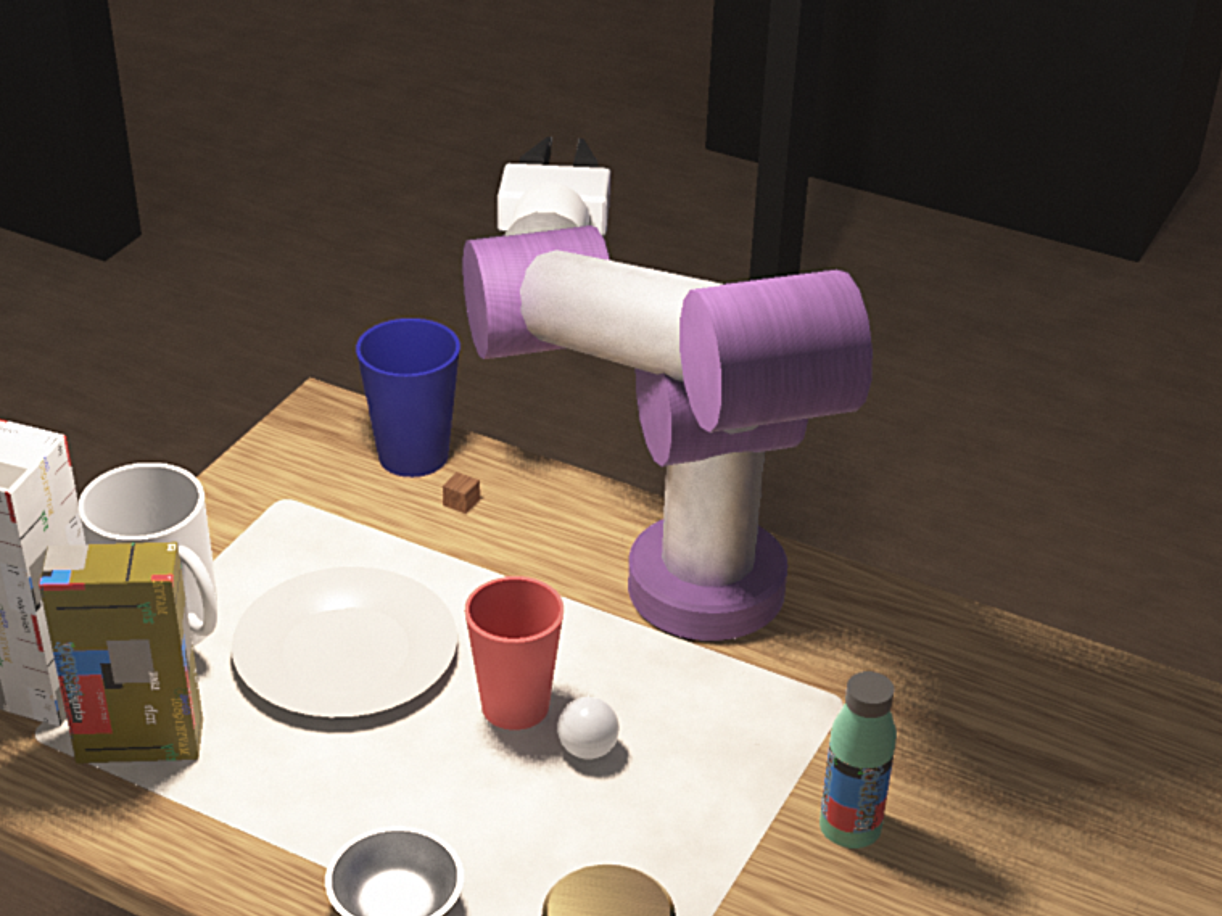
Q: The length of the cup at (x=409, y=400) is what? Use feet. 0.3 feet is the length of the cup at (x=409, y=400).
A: 0.3 feet
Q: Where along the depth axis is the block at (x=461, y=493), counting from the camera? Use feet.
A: approx. 3.8 feet
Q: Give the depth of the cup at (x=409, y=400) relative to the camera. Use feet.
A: approx. 3.8 feet
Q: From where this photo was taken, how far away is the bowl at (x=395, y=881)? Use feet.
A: approx. 3.1 feet
